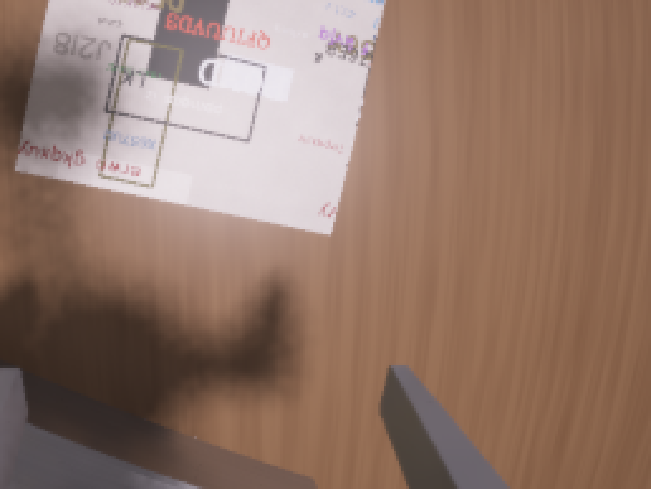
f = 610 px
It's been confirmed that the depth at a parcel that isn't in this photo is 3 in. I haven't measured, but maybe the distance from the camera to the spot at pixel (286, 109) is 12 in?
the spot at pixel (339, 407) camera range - 12 in
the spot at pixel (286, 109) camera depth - 9 in
